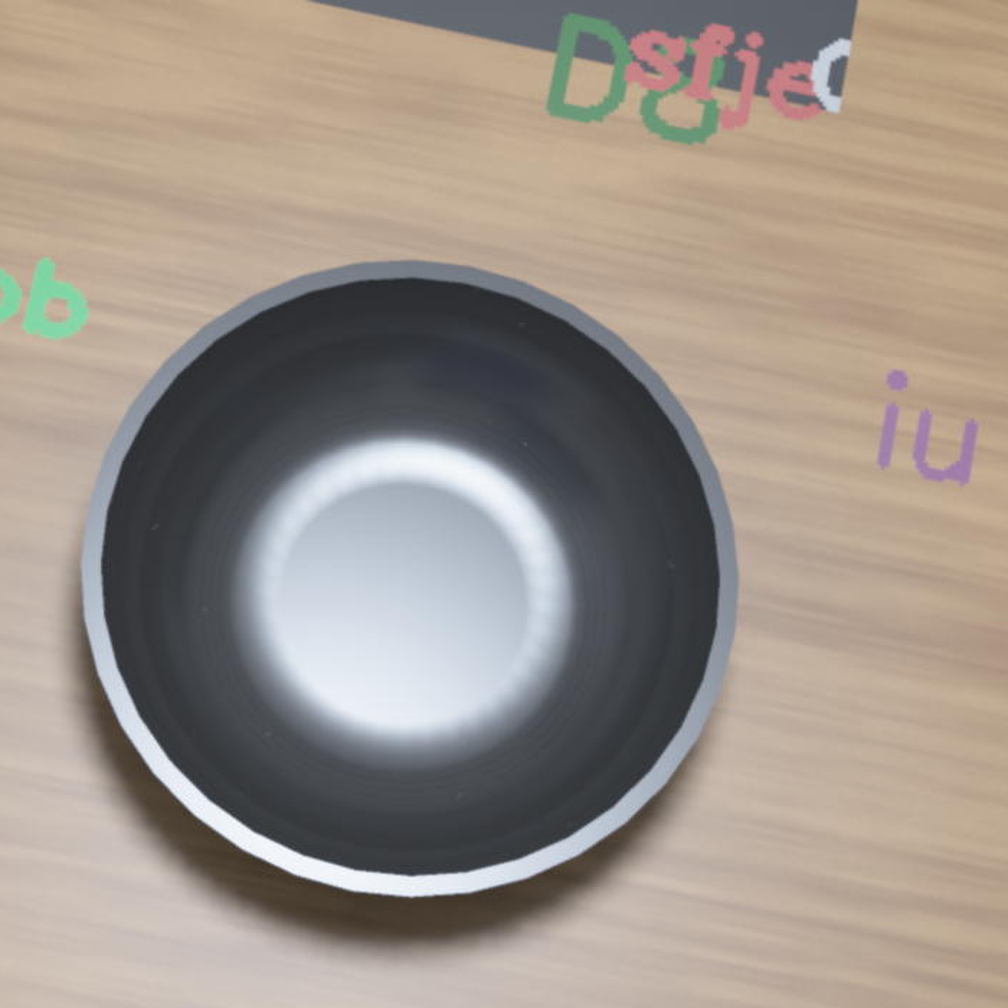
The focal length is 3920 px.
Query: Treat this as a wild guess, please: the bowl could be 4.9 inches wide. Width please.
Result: 4.1 inches.
